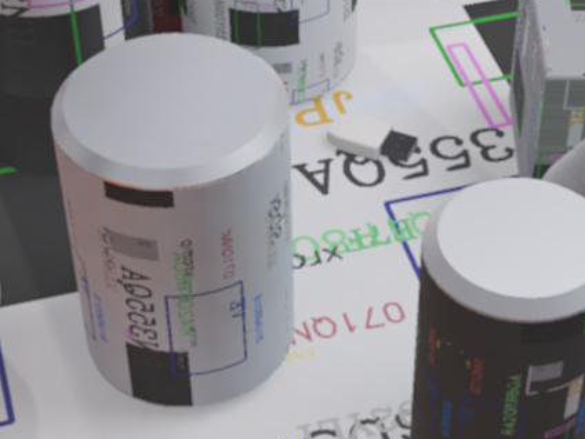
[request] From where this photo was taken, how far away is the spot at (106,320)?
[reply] Approx. 52 centimeters
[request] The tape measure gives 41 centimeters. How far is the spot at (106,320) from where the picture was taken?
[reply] 41 centimeters
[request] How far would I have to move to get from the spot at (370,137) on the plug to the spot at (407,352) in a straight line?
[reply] Approx. 9 centimeters
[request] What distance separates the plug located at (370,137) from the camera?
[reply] Approx. 50 centimeters
